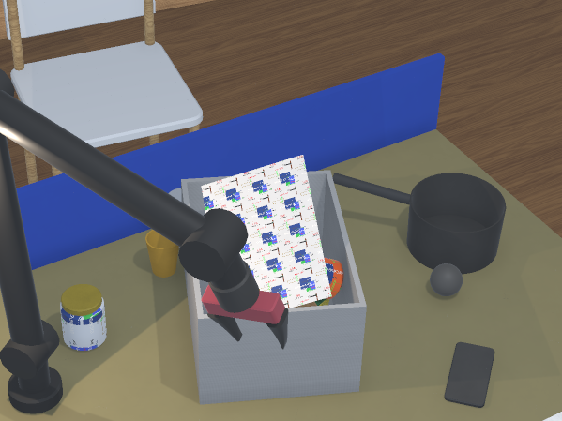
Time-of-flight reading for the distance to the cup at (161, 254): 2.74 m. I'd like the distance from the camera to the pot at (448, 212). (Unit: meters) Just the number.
2.97
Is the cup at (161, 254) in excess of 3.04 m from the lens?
no
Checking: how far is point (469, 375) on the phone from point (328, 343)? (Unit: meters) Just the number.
0.31
